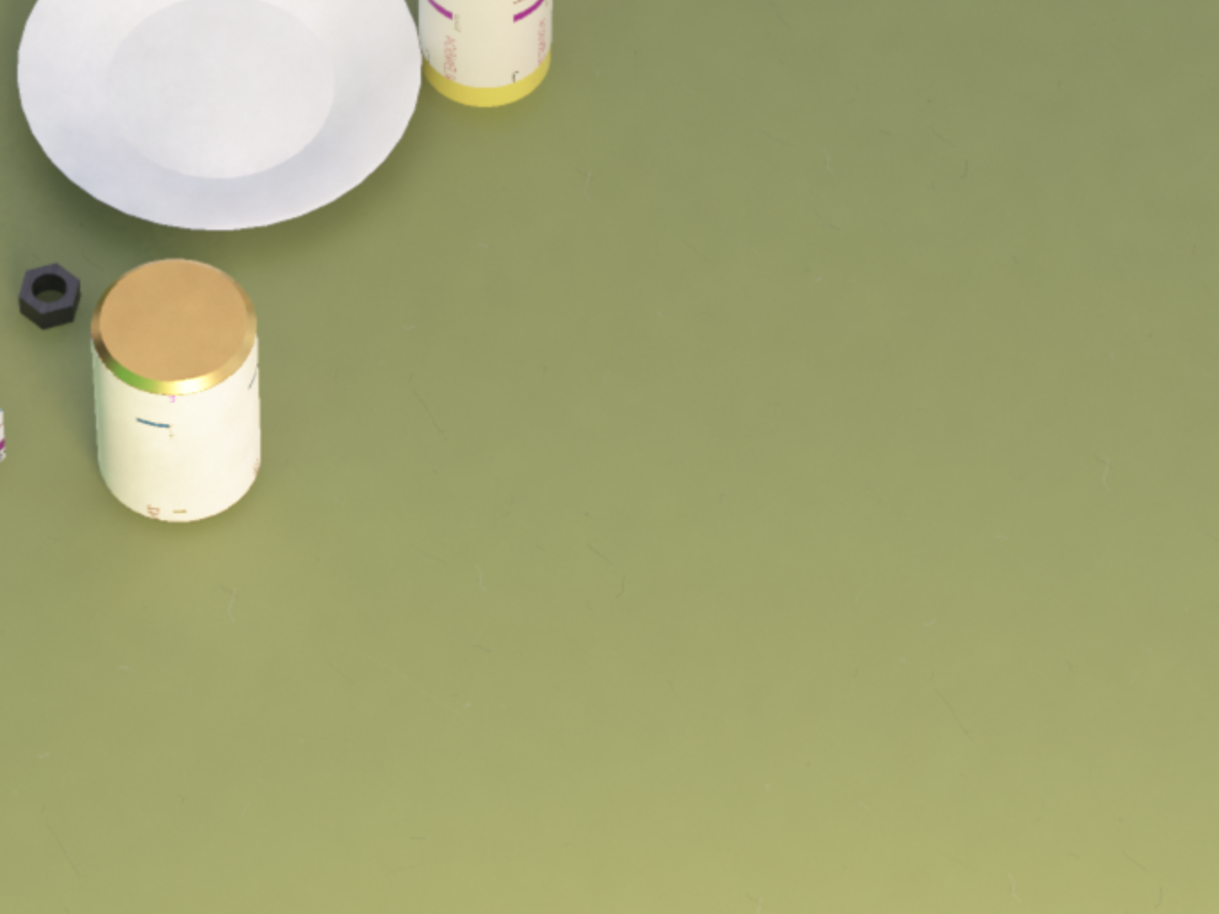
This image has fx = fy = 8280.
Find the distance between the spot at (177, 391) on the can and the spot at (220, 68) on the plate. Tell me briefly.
Approximately 28cm.
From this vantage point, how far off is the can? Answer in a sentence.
It's roughly 367cm from the lens.
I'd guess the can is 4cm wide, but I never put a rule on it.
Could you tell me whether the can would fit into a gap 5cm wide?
No.
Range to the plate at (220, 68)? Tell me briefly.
Close to 390cm.
